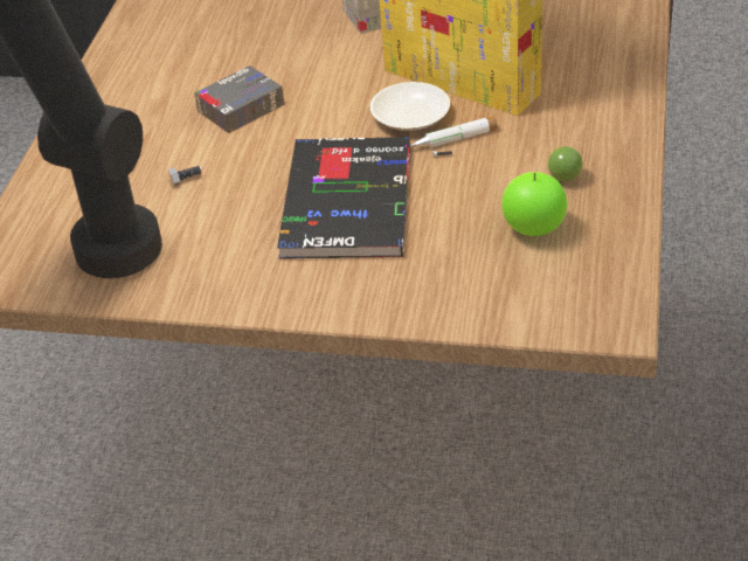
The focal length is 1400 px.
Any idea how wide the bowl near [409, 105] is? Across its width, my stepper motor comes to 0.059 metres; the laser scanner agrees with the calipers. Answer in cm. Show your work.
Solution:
Depth ~ 169.6 cm
Opposite edges: (371, 106), (449, 106)
Span in the image = 449 - 371 = 78 px
True span = depth * span in the image / focal length = 169.6 * 78 / 1400 = 9.4 cm
